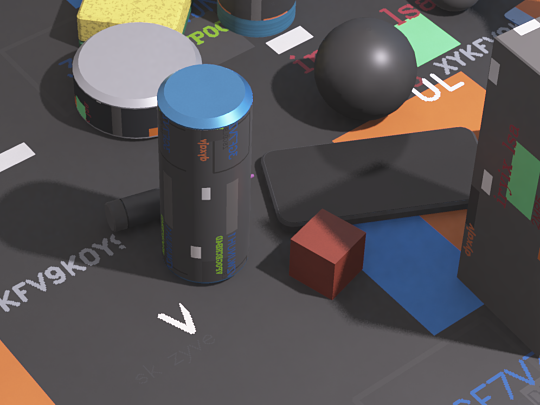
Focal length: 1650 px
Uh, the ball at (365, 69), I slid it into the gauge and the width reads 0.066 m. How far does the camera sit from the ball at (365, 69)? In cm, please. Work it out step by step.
Actual size ~ 6.6 cm, as given
Edge pixels: (328, 105), (402, 32)
Size in the image = sqrt((402 - 328)**2 + (105 - 32)**2) = 104 px
Depth = focal length * actual size / size in the image = 1650 * 6.6 / 104 = 104.7 cm
